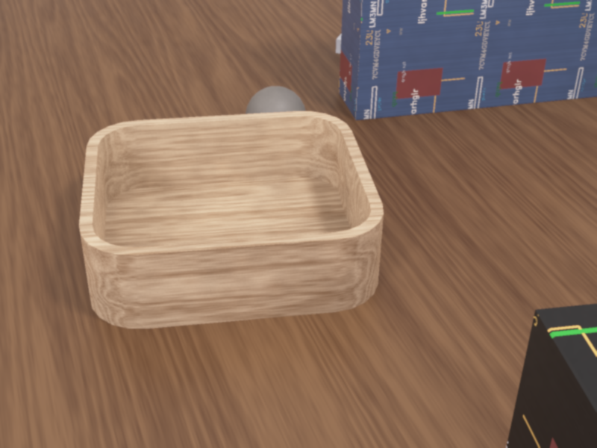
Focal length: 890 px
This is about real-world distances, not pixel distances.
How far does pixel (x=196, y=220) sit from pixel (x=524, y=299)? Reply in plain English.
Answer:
That's roughly 239 mm.
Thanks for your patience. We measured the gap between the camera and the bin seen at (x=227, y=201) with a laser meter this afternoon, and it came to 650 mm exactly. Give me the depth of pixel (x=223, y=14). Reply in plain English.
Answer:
966 mm from the camera.
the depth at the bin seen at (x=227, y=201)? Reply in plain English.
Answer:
650 mm.
